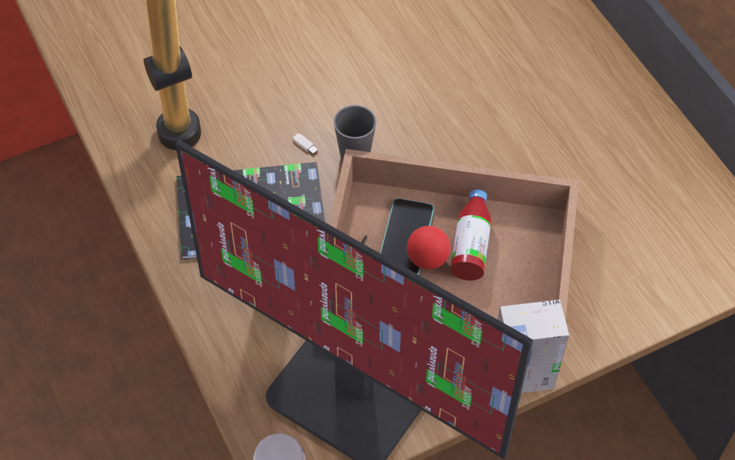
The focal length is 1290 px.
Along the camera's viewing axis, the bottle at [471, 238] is 7 feet out.
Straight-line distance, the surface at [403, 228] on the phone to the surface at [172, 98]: 1.5 feet.
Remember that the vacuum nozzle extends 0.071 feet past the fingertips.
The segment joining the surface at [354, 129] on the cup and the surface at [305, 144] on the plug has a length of 0.3 feet.
